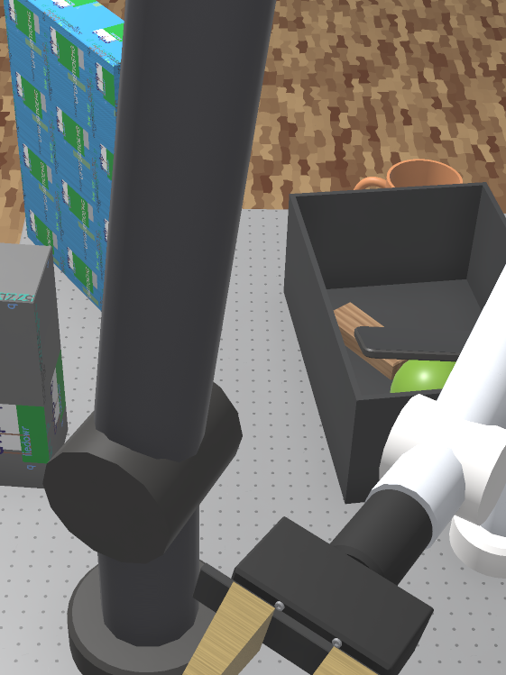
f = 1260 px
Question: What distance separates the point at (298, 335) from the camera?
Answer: 1237mm

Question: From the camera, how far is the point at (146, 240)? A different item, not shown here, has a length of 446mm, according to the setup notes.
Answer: 674mm

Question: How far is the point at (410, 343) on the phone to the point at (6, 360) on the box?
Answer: 348mm

